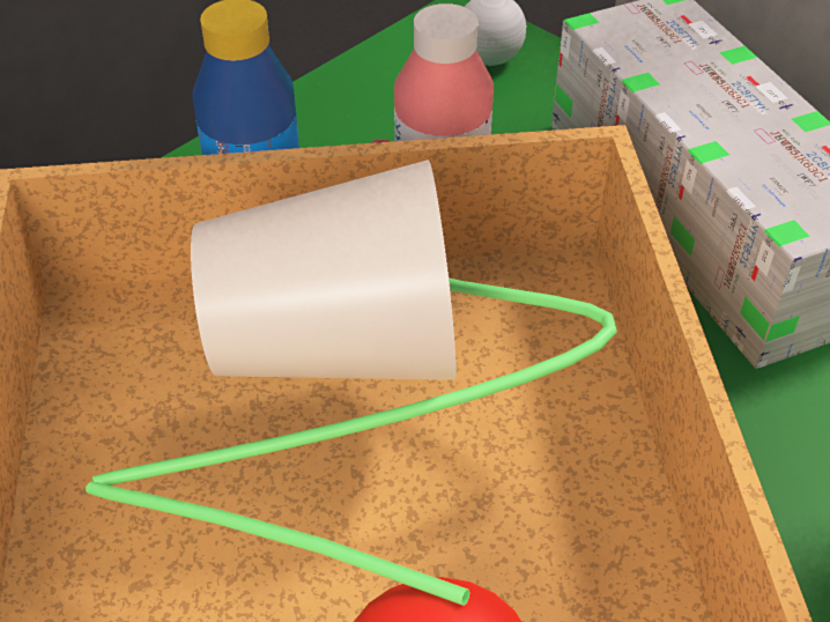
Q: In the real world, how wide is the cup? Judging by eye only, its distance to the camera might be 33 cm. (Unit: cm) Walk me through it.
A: Distance from the camera: about 42.6 cm
Edges: (194, 300), (446, 269)
Apparent span = sqrt((446 - 194)^2 + (300 - 269)^2) = 254 px
Focal length: about 1150 px
Real span = distance from the camera * apparent span / focal length = 42.6 * 254 / 1150 = 9.4 cm
